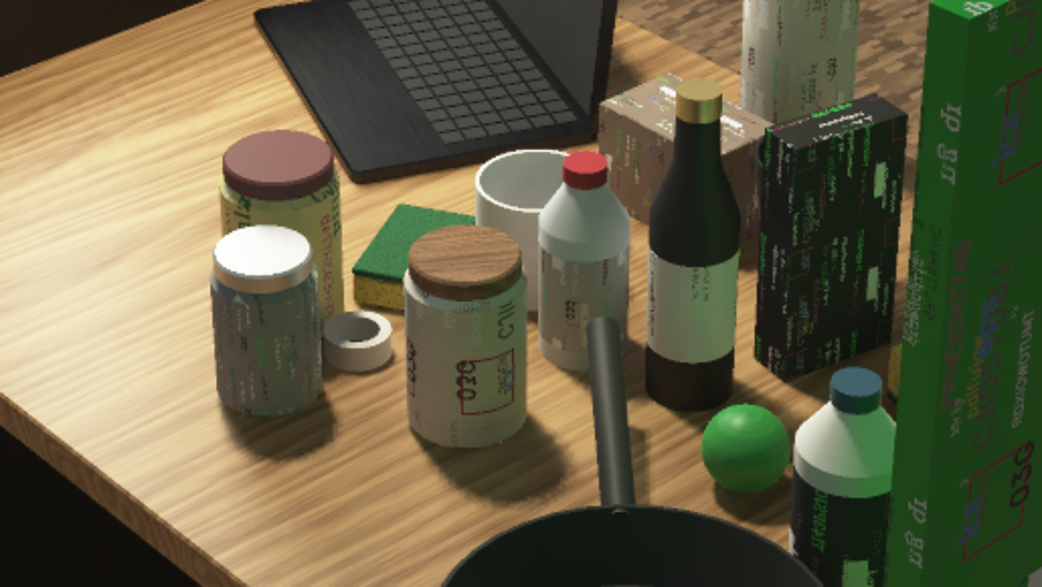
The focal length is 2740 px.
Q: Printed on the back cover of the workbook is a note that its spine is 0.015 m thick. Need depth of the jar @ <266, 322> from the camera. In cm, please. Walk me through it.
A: True span ≈ 12.9 cm
Opposite edges: (261, 225), (269, 417)
Span in the image = √((269 − 261)² + (417 − 225)²) = 192 px
Distance = focal length × true span / span in the image = 2740 × 12.9 / 192 = 184.1 cm
